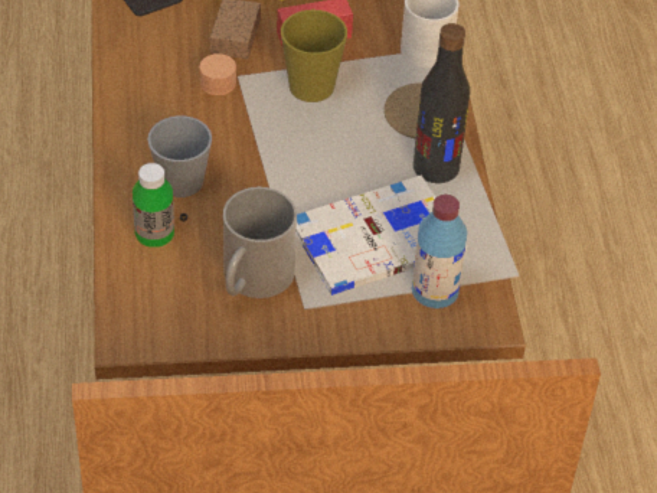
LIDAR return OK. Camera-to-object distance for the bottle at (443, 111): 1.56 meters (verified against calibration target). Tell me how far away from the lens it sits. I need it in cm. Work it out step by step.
Depth ≈ 156.0 cm, as given
There's nothing to calculate: the depth is 156.0 cm.
